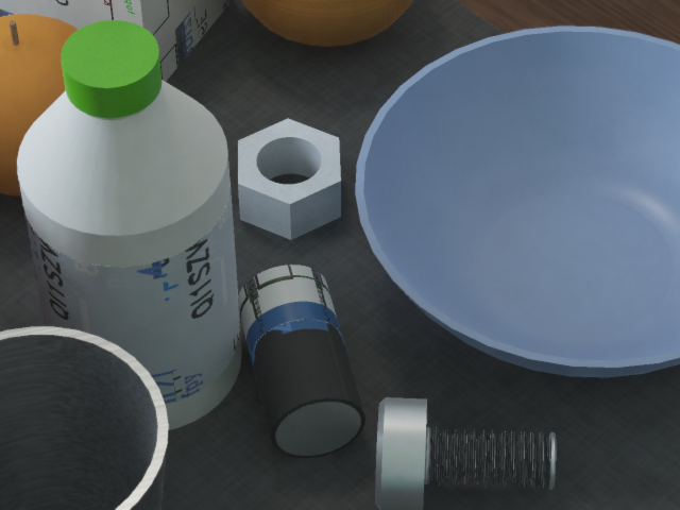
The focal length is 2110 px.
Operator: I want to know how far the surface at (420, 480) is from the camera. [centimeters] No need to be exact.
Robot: 69
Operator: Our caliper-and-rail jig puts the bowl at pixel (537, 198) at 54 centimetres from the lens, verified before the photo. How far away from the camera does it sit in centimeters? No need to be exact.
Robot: 54
